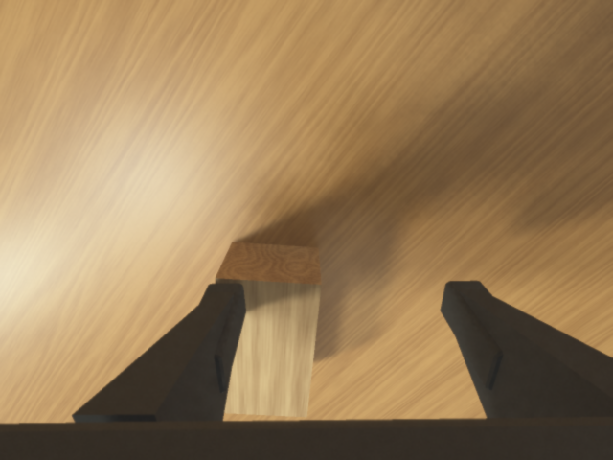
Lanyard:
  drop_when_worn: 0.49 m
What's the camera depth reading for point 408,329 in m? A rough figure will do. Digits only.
0.12
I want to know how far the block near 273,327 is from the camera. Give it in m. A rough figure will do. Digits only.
0.09
